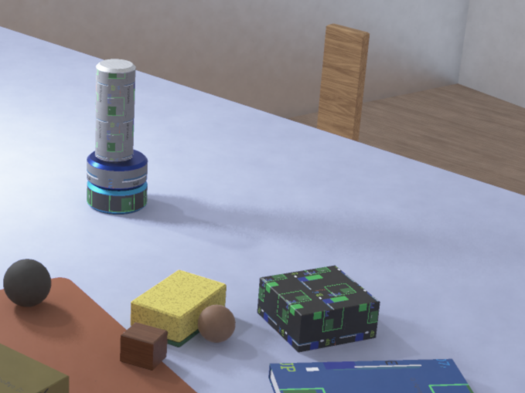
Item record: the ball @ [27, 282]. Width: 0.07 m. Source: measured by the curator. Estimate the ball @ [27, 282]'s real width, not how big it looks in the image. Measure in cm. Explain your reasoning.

True span ≈ 7.0 cm (from the question)
No estimate is needed, so the answer is 7.0 cm.
